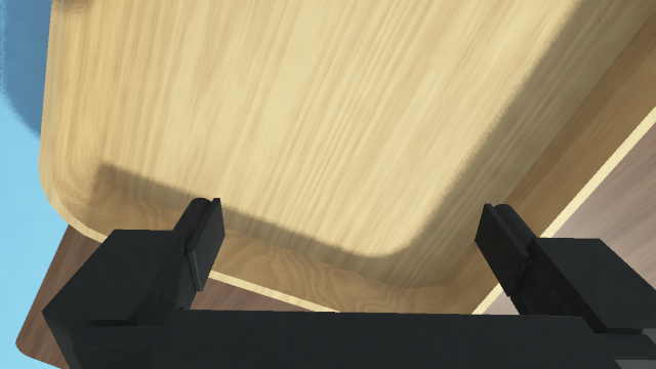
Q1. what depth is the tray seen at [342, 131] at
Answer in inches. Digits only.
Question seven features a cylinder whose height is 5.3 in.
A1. 8.7

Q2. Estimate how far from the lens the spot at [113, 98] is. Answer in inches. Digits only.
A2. 8.3

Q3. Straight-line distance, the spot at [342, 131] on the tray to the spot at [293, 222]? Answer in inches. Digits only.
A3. 3

